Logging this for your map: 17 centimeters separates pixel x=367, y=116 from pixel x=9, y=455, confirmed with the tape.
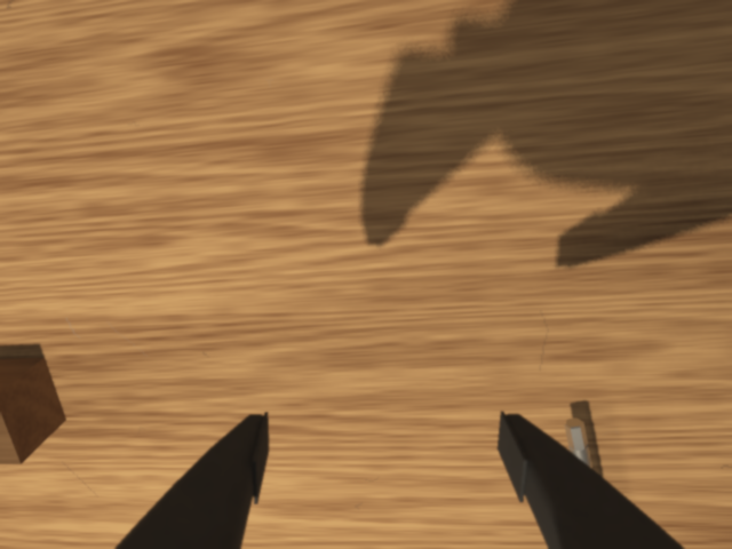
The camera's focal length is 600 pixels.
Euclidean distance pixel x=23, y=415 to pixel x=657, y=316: 22 centimeters
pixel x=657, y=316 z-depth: 19 centimeters
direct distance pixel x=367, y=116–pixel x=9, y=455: 17 centimeters
